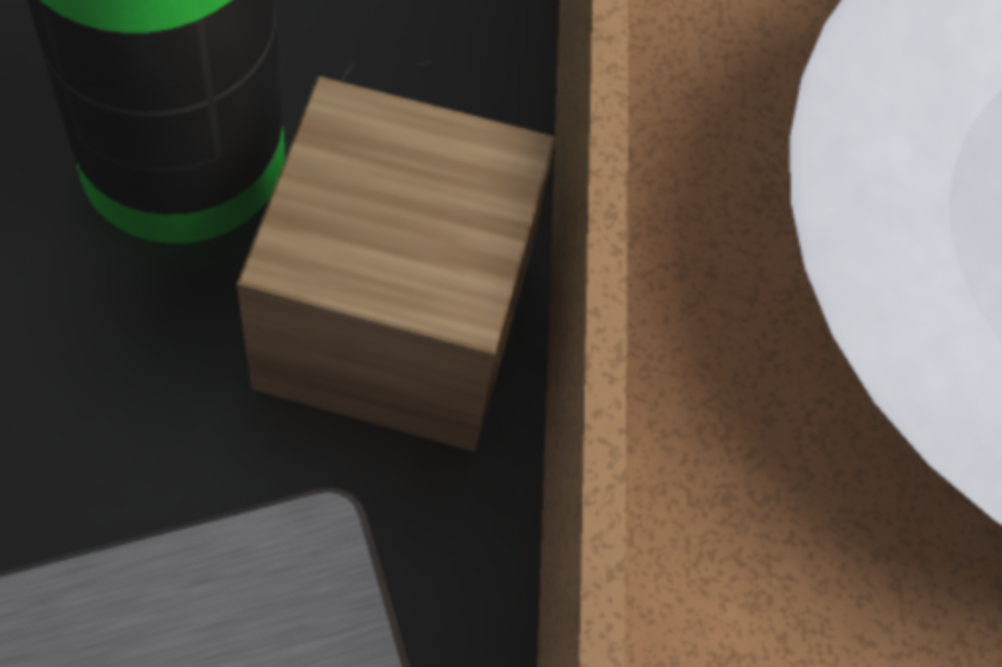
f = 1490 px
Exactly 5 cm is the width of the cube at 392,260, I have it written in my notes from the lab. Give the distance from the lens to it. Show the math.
Real size = 5.0 cm (your figure)
Edge pixels: (260, 222), (518, 295)
Apparent size = √((518 - 260)² + (295 - 222)²) = 268 px
Distance from the camera = focal length × real size / apparent size = 1490 × 5.0 / 268 = 27.8 cm
